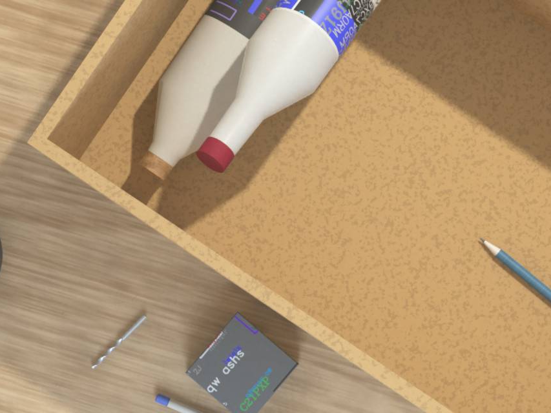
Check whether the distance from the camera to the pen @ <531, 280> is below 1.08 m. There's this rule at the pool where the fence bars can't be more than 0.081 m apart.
no
